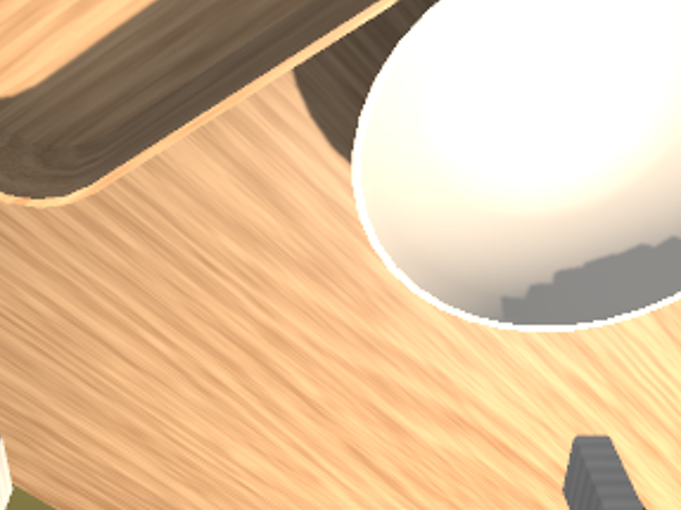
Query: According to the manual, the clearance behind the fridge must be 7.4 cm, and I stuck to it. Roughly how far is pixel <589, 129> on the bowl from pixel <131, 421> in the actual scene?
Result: 28 cm
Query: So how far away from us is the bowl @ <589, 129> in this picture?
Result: 35 cm
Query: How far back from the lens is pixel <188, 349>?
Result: 42.2 cm
